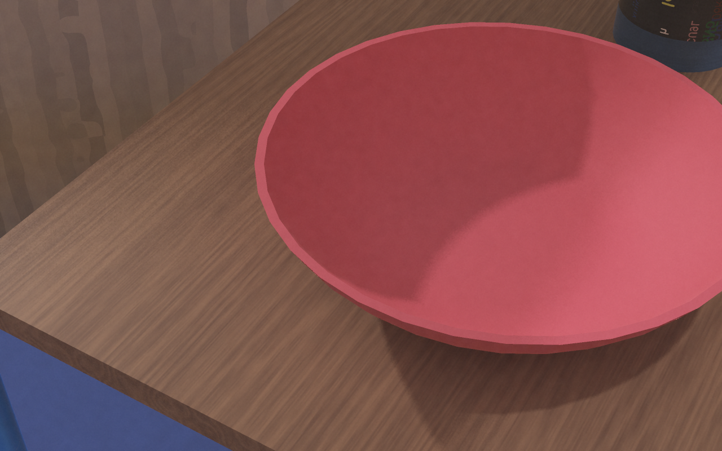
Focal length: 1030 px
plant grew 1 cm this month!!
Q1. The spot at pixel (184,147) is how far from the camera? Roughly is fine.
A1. Depth: 39 cm.

